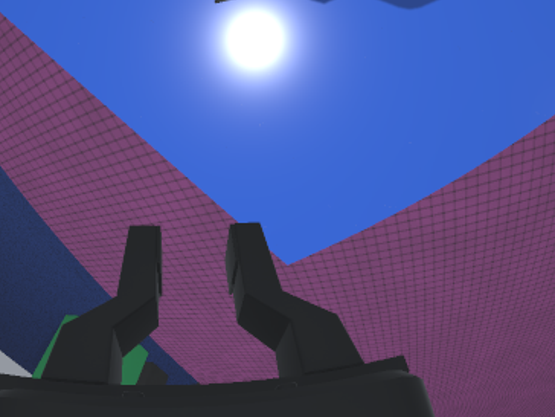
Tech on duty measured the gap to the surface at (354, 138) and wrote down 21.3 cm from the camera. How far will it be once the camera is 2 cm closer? 19.3 cm
